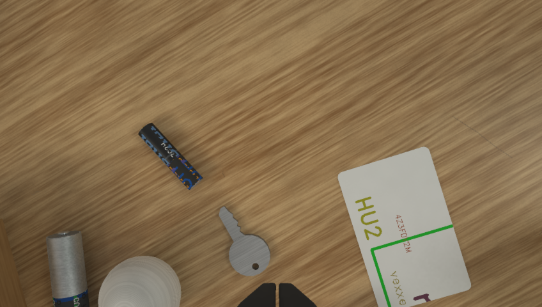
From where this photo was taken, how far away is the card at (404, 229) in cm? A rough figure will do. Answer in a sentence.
Seen from the camera, the card at (404, 229) lies at a depth of 23 cm.
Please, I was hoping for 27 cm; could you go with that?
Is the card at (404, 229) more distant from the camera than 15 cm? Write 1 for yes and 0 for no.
1
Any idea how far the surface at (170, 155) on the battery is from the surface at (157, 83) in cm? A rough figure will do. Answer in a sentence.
Measured point to point, the surface at (170, 155) on the battery and the surface at (157, 83) are 4 cm apart.
